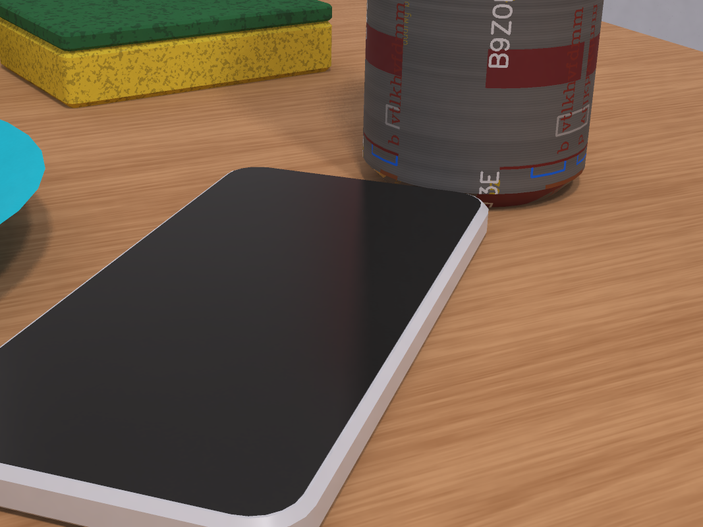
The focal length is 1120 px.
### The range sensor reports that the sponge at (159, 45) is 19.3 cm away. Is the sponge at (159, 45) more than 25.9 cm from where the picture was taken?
No.

